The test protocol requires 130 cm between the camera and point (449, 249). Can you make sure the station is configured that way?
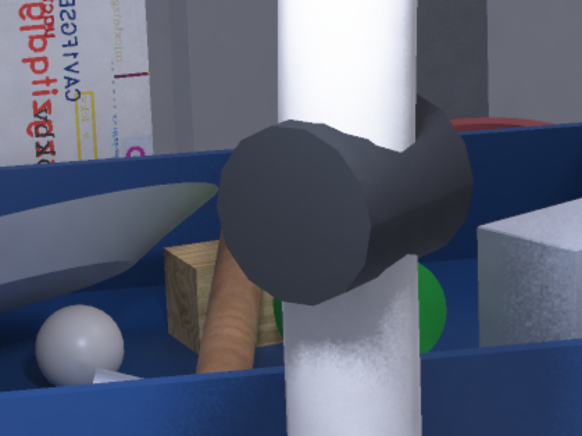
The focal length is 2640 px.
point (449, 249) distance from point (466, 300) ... 8.1 cm
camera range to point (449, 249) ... 148.7 cm
